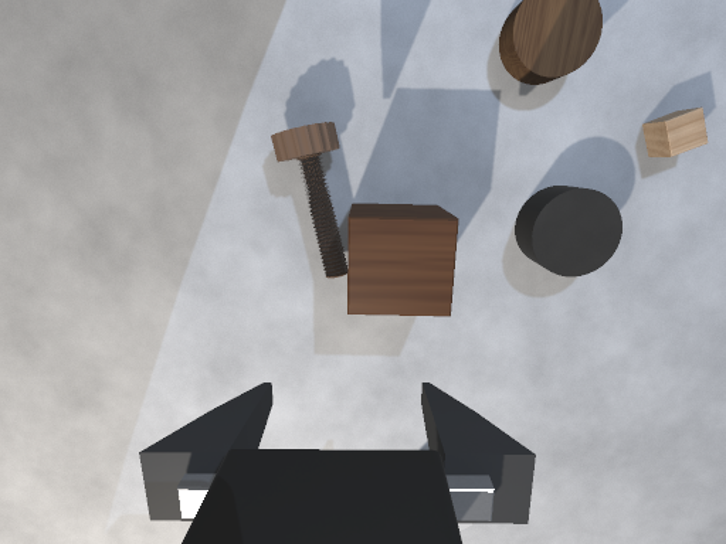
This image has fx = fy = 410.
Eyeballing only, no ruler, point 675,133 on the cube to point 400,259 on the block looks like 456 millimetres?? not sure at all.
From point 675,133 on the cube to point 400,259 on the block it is 181 millimetres.
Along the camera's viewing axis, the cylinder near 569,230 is 246 millimetres out.
